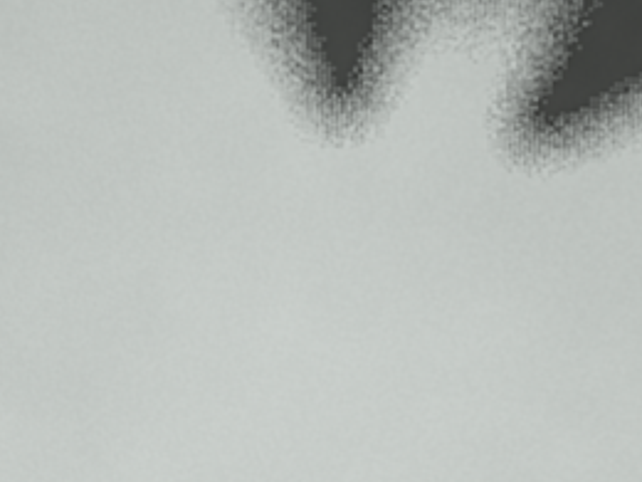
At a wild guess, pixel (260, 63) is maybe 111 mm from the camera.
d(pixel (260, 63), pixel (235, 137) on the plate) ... 9 mm
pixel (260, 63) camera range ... 139 mm
